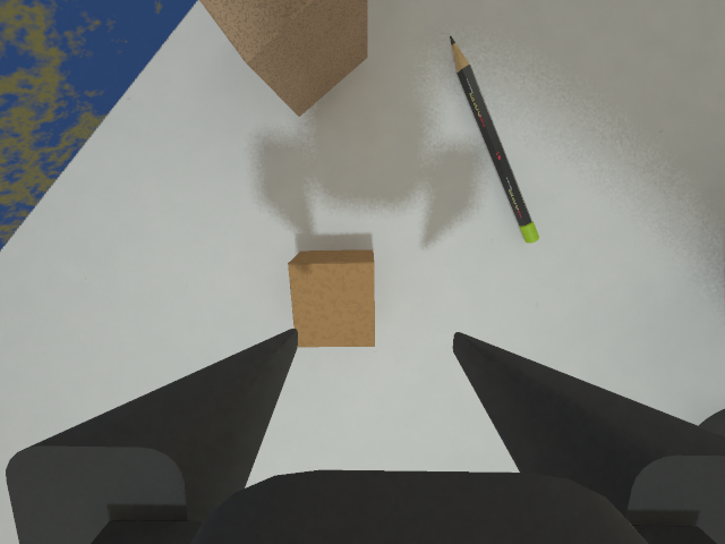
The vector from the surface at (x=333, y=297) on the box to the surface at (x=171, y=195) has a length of 15 cm.
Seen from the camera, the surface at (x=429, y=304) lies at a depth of 25 cm.
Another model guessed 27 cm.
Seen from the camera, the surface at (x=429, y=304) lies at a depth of 25 cm.
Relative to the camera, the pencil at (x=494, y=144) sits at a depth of 20 cm.
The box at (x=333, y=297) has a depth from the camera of 20 cm.
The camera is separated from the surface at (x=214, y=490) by 6 cm.
